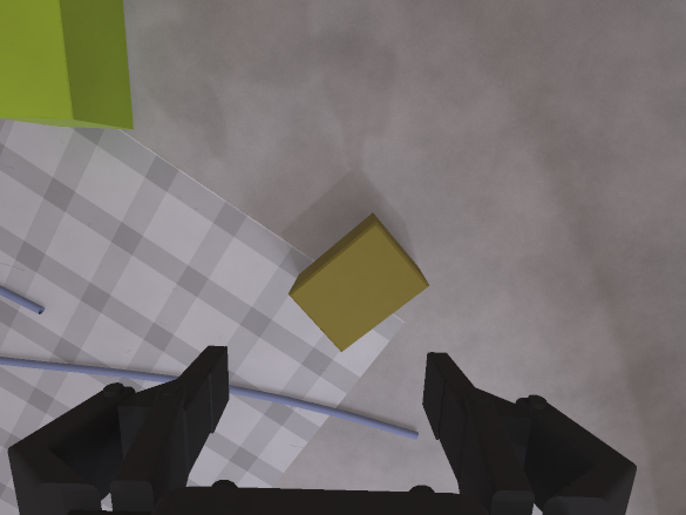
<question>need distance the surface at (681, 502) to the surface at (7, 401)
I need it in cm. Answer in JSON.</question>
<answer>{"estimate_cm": 51.7}</answer>
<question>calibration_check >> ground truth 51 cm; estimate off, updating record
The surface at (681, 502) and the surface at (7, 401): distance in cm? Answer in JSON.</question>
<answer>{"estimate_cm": 51}</answer>
